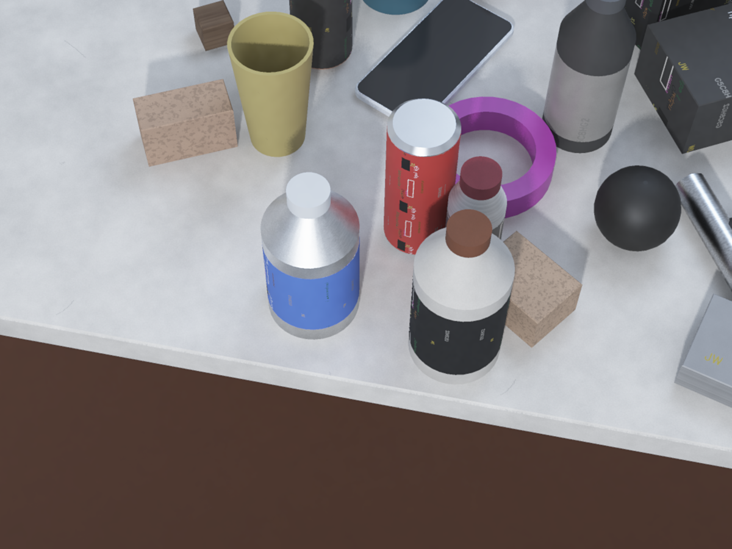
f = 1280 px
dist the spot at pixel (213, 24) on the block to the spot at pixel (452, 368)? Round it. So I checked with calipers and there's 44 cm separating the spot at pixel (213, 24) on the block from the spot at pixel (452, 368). That's given as 44 cm.
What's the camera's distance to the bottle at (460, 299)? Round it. The camera is 98 cm from the bottle at (460, 299).
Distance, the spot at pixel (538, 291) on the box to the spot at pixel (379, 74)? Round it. It comes to 30 cm.
